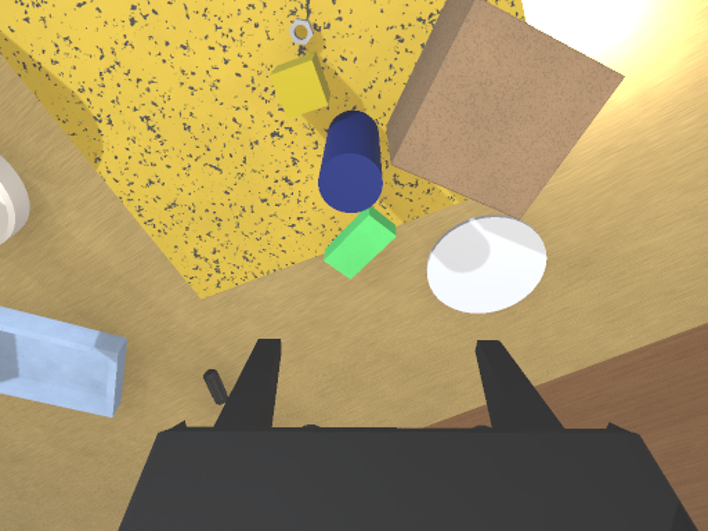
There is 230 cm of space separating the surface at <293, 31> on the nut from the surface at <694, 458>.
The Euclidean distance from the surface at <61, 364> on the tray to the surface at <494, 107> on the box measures 46.2 cm.
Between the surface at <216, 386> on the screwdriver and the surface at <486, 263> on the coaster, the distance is 28.6 cm.
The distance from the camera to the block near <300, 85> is 27.4 cm.
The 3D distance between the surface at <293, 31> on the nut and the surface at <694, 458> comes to 230 cm.
